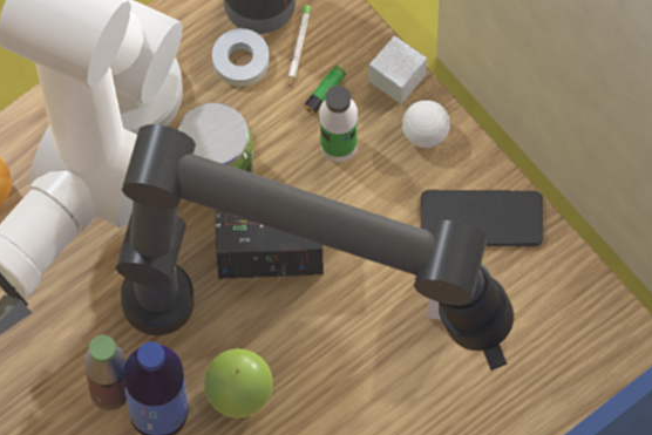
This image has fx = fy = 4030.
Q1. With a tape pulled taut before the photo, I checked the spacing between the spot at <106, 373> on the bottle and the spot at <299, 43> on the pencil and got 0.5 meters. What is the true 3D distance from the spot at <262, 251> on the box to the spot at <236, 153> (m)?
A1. 0.1 meters

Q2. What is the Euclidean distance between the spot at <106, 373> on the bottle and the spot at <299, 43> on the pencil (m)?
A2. 0.5 meters

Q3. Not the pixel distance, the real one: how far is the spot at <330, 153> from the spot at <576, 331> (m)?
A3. 0.3 meters

